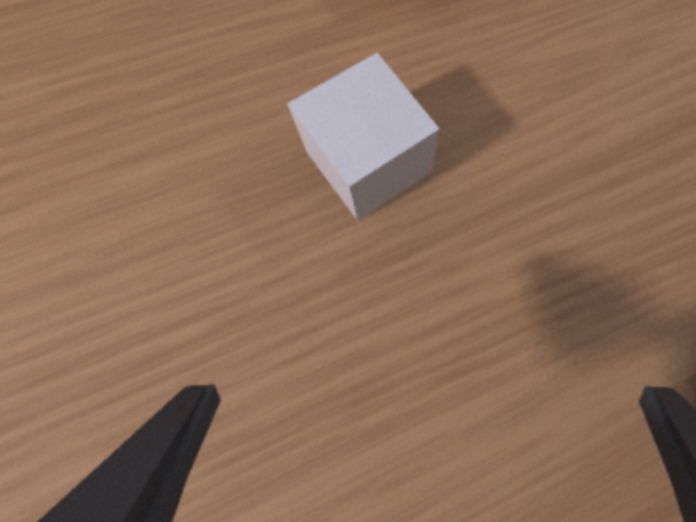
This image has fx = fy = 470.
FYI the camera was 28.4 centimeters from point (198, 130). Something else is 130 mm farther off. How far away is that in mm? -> 414
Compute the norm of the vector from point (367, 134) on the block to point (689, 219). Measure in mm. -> 194
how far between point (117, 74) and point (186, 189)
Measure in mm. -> 84
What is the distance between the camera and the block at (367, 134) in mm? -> 218
